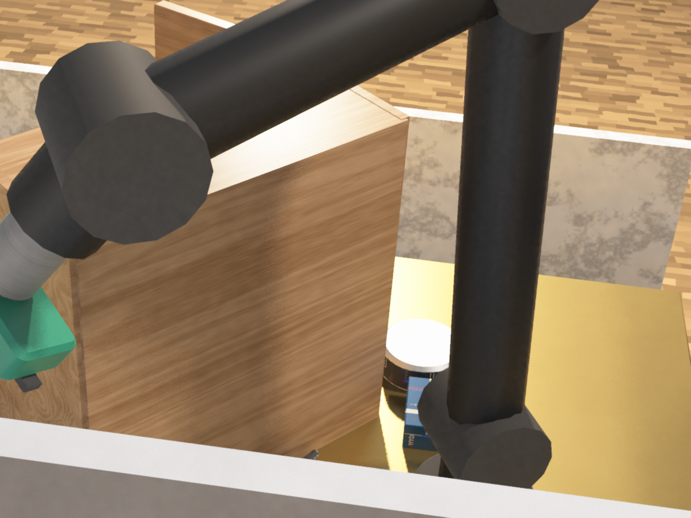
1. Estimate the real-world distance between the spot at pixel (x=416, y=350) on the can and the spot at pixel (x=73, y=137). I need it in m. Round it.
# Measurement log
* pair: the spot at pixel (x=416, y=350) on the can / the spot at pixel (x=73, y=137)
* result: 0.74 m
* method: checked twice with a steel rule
No need to estimate: it's 0.74 m.
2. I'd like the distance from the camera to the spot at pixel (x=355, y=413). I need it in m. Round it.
Depth: 1.38 m.
